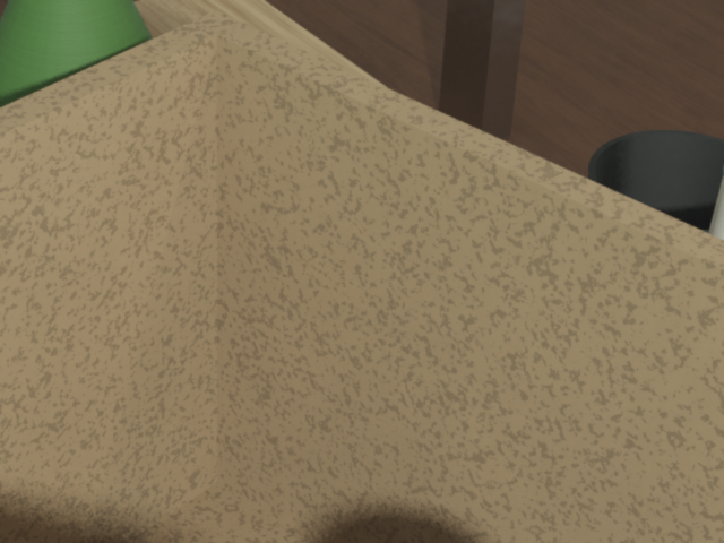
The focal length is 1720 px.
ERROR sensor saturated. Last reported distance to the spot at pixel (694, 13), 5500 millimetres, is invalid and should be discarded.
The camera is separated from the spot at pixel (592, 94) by 2415 millimetres.
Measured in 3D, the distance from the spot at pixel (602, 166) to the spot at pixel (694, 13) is 1915 millimetres.
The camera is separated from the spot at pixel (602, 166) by 800 millimetres.
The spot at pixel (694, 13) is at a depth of 2641 millimetres.
